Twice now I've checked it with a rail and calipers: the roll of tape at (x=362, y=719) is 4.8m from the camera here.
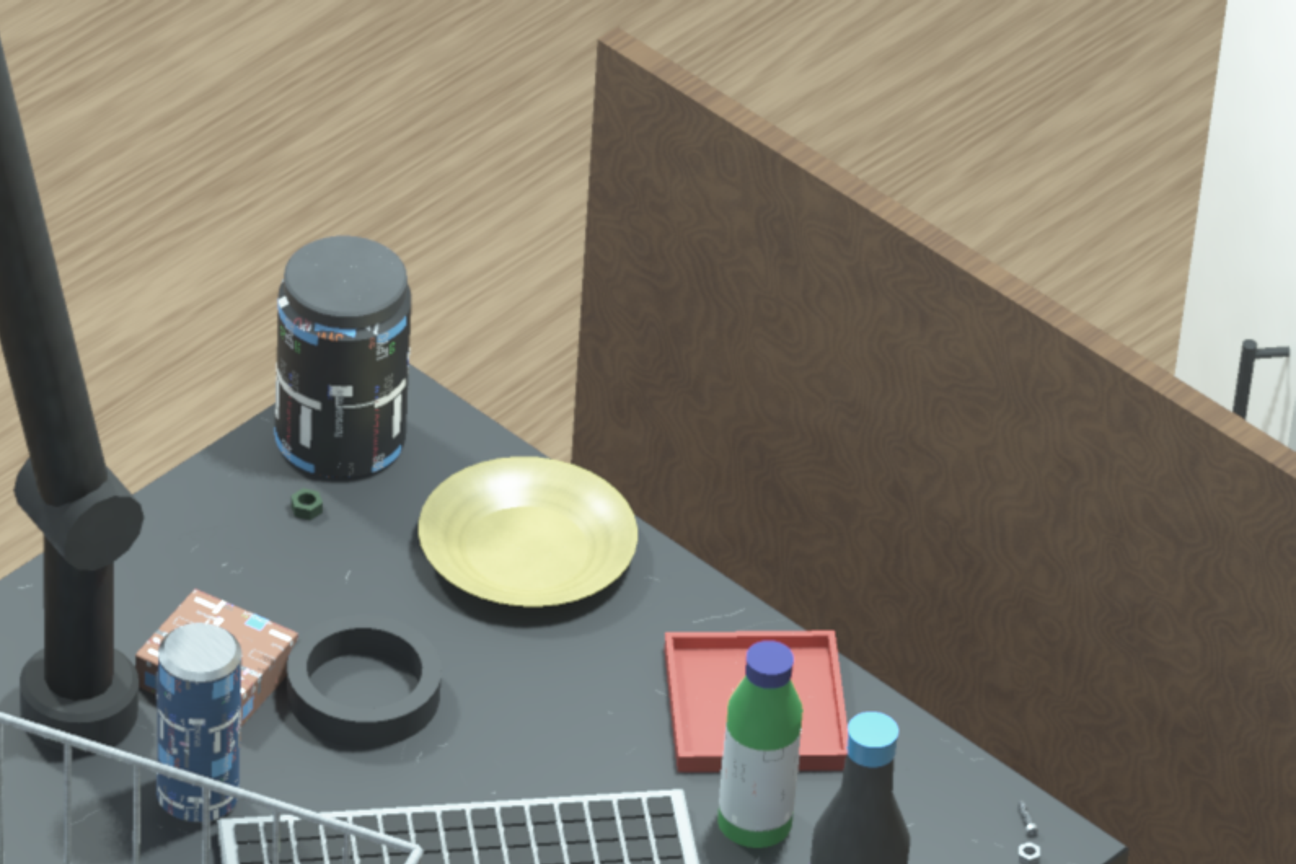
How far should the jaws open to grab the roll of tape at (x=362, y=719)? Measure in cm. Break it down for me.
Distance = 480.0 cm, as given
Edge pixels: (287, 681), (439, 681)
Size in the image = 439 - 287 = 152 px
Focal length ≈ 7010 px
True size = distance * size in the image / focal length = 480.0 * 152 / 7010 = 10.4 cm
